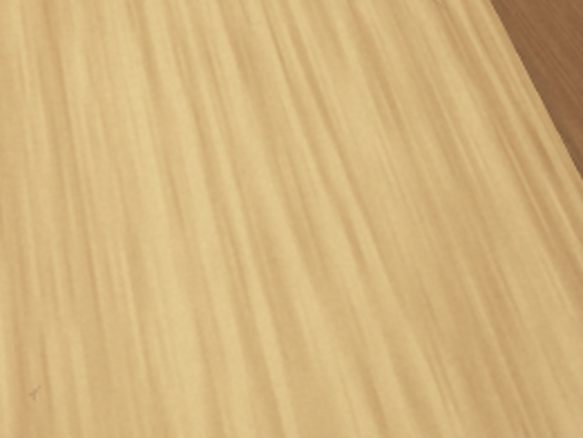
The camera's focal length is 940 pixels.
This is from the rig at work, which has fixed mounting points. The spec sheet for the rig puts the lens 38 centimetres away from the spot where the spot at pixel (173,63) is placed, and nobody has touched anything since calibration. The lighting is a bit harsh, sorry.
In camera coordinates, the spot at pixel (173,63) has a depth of 38 centimetres.
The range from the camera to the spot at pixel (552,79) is 41 centimetres.
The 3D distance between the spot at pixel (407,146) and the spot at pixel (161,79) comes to 10 centimetres.
